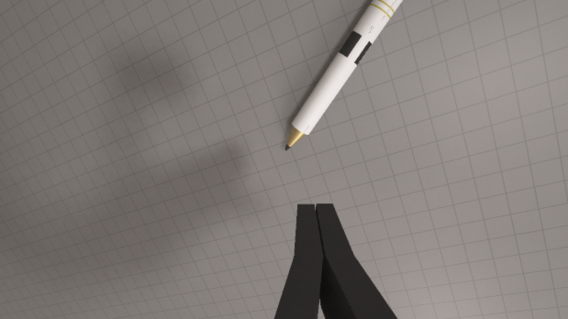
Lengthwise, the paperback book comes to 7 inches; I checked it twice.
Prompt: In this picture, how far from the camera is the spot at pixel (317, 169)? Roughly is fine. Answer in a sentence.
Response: I'd say 8 inches.

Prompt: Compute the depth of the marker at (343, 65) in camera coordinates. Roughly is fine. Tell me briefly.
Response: Estimated at 7 inches.

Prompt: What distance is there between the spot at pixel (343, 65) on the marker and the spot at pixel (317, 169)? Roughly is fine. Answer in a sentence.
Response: It's about 3 inches.

